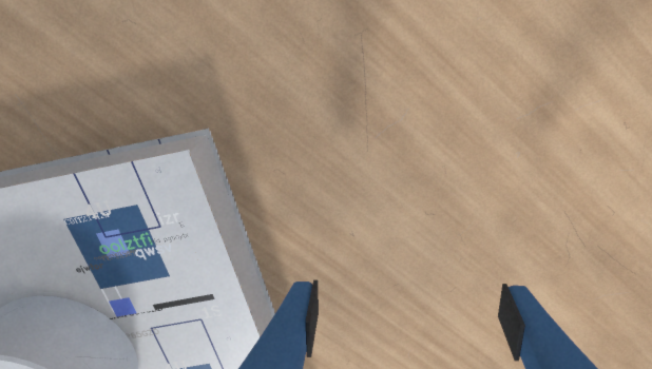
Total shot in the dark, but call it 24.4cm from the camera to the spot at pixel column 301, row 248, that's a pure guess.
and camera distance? 21.1cm
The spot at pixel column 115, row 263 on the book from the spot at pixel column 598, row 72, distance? 19.1cm
